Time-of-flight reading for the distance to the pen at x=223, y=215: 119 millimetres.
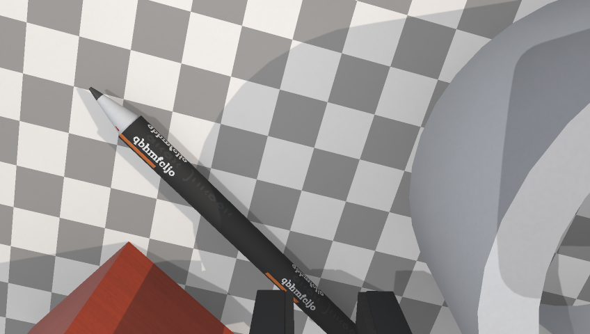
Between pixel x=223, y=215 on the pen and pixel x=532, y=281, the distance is 72 millimetres.
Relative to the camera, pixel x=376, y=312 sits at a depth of 102 millimetres.
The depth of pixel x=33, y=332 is 129 millimetres.
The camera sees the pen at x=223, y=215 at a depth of 119 millimetres.
